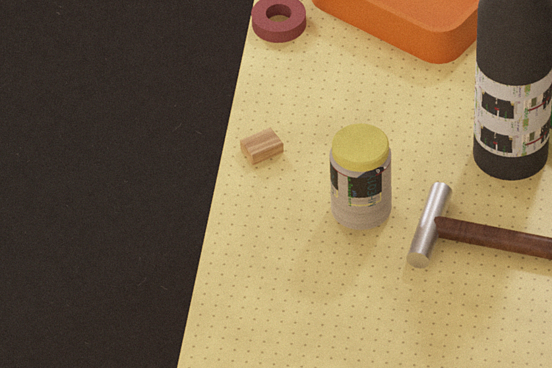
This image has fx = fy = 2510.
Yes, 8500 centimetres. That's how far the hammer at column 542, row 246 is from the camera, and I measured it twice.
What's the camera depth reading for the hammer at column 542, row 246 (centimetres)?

I think there's been a mix-up: it looks like 280 centimetres, not 8500 centimetres.

